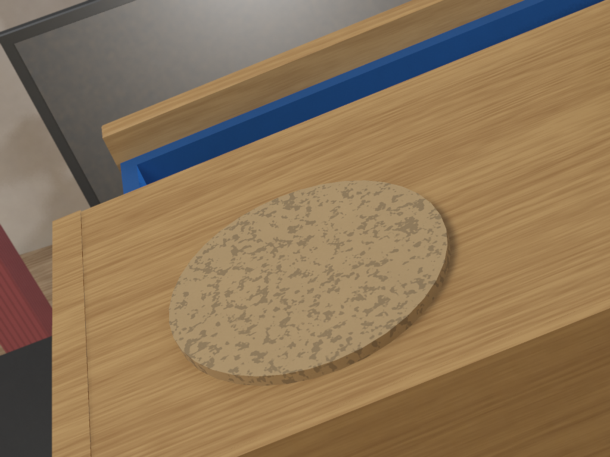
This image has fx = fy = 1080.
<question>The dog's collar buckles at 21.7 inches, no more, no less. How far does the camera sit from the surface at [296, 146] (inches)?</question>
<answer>The surface at [296, 146] sits about 16.5 inches away.</answer>
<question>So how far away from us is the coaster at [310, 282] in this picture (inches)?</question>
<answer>13.4 inches.</answer>
